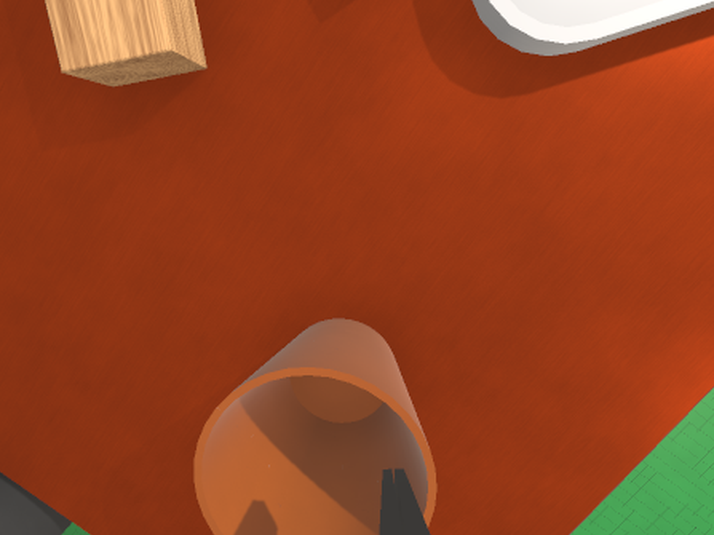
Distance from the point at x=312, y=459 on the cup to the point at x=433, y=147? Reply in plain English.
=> Around 16.7 cm, point to point.
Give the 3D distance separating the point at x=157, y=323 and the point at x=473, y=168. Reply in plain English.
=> Around 19.1 cm, point to point.
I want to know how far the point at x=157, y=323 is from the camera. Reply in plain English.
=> Looks like 30.5 cm.
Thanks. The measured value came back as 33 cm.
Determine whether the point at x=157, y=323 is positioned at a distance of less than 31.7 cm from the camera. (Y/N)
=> N
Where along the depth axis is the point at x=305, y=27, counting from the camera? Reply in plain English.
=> It's 29.3 cm away.
